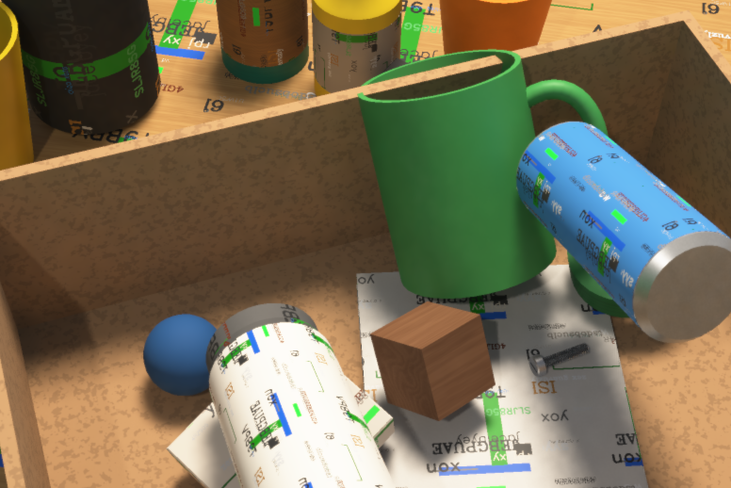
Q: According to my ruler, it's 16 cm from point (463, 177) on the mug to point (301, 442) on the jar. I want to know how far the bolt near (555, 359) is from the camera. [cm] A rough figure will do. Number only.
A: 60
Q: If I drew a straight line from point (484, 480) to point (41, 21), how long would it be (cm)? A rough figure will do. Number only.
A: 32
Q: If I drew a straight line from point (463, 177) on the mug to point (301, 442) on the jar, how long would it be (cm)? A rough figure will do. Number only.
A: 16
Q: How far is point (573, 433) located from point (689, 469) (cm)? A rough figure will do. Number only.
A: 6
